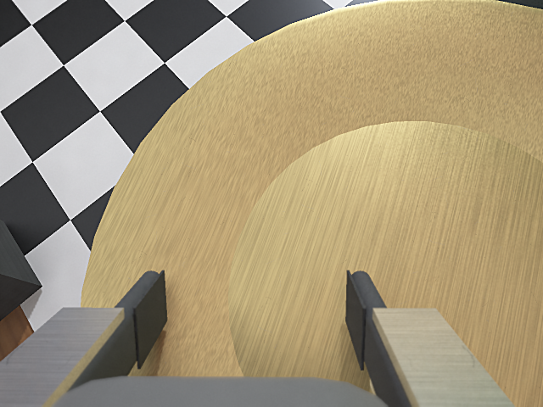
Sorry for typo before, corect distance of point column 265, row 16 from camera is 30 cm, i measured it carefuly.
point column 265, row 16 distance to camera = 30 cm
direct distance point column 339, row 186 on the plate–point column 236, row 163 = 5.9 cm
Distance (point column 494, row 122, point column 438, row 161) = 3.7 cm
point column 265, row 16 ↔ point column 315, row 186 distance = 13.5 cm
